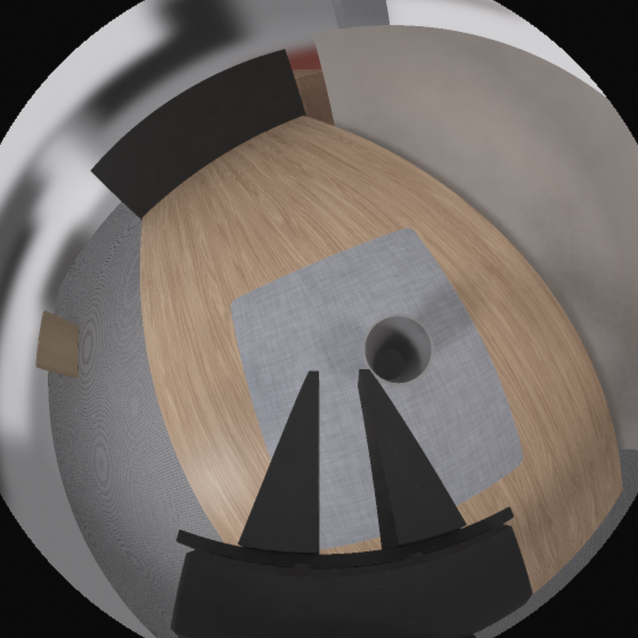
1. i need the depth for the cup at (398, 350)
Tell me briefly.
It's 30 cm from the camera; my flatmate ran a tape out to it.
That's 30 cm.
